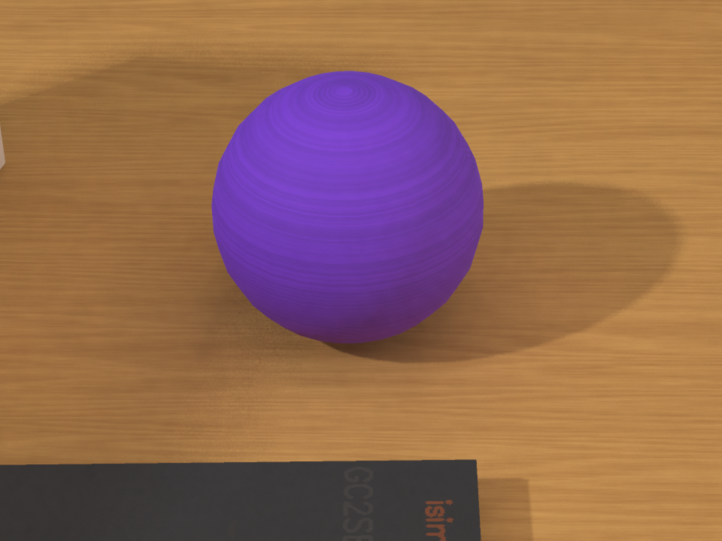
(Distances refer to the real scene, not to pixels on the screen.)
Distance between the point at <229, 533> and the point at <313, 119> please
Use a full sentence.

The straight-line distance between the point at <229, 533> and the point at <313, 119> is 100 millimeters.

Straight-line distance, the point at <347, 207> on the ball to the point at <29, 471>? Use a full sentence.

Taking depth into account, the point at <347, 207> on the ball and the point at <29, 471> are 94 millimeters apart.

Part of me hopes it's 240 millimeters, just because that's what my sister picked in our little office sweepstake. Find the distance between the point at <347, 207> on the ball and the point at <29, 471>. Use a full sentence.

As the crow flies, the point at <347, 207> on the ball to the point at <29, 471> is 94 millimeters.

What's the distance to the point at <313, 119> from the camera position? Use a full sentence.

Seen from the camera, the point at <313, 119> lies at a depth of 490 millimeters.

